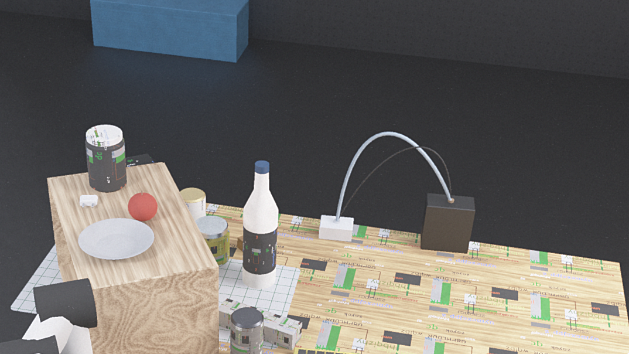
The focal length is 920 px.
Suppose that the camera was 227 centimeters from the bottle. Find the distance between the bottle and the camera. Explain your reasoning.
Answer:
Distance = 227.0 cm (from the question)
There's nothing to calculate: the depth is 227.0 cm.
